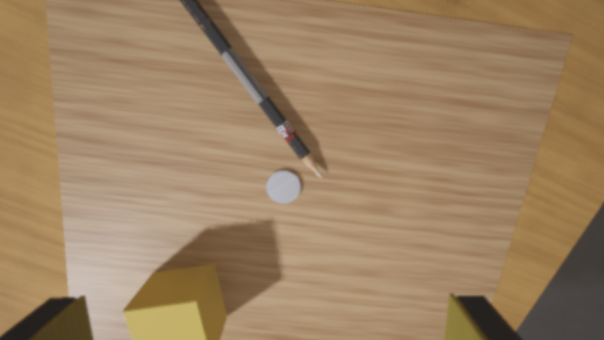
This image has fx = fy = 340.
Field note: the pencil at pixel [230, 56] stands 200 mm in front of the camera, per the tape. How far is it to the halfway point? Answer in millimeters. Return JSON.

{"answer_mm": 100}

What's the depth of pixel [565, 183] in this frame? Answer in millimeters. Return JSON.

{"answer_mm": 229}

